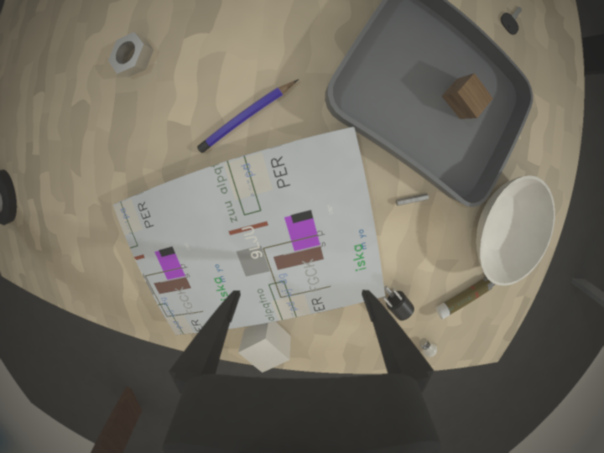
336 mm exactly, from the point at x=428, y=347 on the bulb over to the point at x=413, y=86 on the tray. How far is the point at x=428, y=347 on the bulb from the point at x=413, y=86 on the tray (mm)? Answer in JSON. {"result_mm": 336}
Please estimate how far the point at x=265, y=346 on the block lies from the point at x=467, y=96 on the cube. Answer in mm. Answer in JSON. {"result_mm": 340}
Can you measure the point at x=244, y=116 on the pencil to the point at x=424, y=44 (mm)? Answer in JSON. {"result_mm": 205}
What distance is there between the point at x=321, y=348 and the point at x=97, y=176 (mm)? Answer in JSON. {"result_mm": 373}
